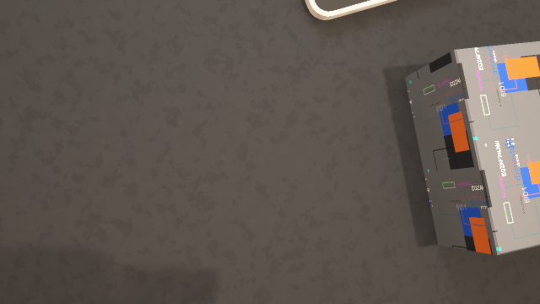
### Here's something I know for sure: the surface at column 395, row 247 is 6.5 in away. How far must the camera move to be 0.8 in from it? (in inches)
5.7 in

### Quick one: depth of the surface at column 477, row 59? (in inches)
roughly 5.7 in

